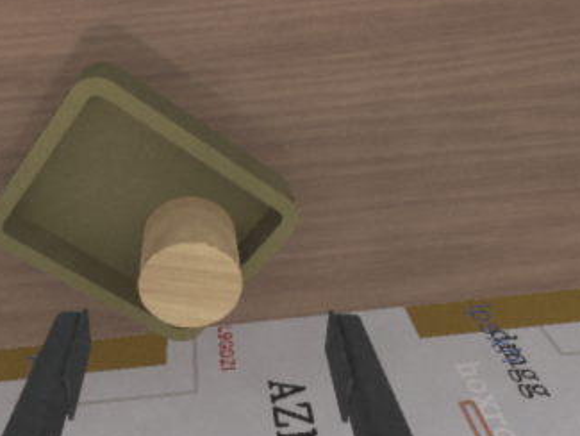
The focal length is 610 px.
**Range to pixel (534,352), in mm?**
Around 495mm

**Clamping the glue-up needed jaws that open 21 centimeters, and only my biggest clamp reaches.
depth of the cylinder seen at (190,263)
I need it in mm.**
Around 232mm

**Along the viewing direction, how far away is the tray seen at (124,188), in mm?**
Around 252mm

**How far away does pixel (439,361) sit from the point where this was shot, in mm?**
Around 488mm

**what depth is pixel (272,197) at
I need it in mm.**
Around 245mm

